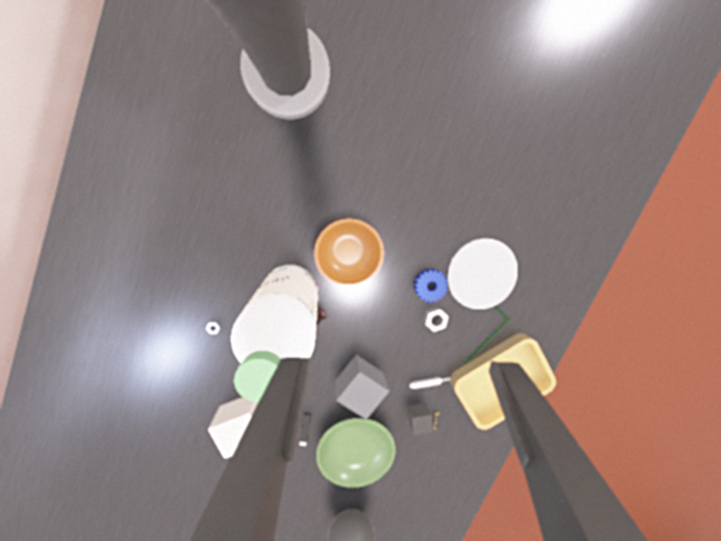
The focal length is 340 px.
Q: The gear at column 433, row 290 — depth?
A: roughly 42.3 cm
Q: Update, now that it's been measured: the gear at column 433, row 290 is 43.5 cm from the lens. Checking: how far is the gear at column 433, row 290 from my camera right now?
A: 43.5 cm
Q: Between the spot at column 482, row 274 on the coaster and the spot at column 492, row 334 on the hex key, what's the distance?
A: roughly 8.9 cm
